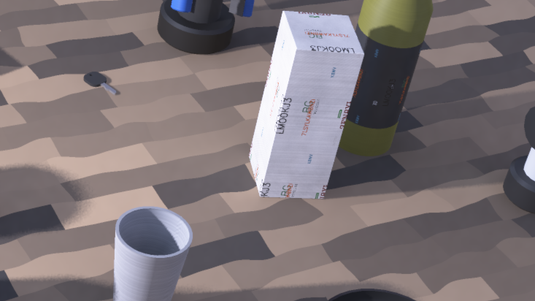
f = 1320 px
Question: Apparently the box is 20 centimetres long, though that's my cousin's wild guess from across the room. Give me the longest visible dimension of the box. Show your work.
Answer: Distance ≈ 139.3 cm
Edges: (284, 197), (327, 14)
Span in the image = √((327 - 284)² + (197 - 14)²) = 188 px
Physical span = distance × span in the image / focal length = 139.3 × 188 / 1320 = 19.8 cm
